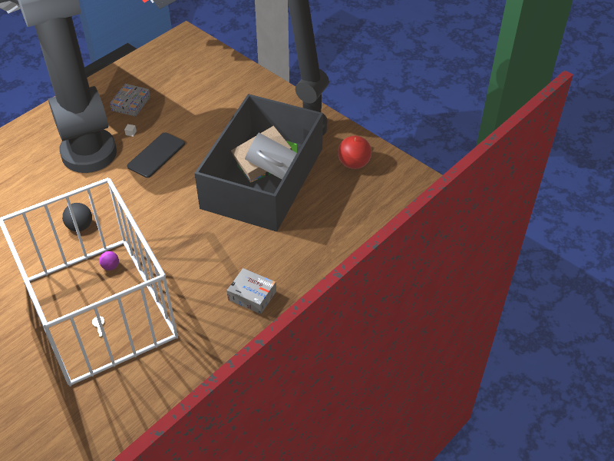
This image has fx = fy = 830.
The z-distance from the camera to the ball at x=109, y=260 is 184 centimetres.
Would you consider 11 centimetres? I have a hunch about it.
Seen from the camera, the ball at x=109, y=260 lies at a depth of 184 centimetres.
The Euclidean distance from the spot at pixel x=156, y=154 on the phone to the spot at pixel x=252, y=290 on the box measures 52 centimetres.
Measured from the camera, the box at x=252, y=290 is 179 centimetres away.
